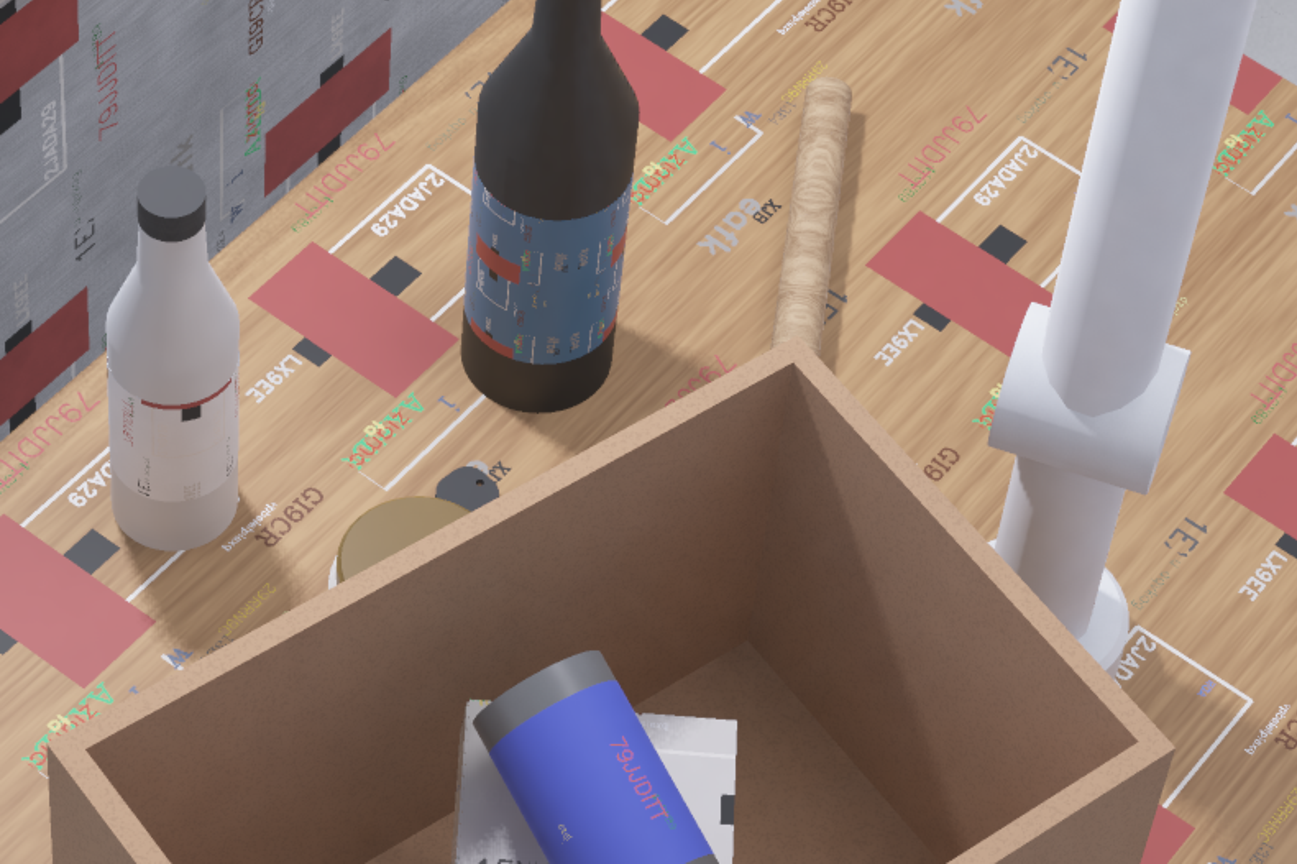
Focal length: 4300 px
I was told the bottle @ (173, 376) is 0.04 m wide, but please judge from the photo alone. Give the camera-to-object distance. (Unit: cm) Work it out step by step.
Physical size: about 5.9 cm
Endpoints: (107, 358), (238, 358)
Size in the image = 238 - 107 = 131 px
Distance from the camera = focal length * physical size / size in the image = 4300 * 5.9 / 131 = 193.7 cm
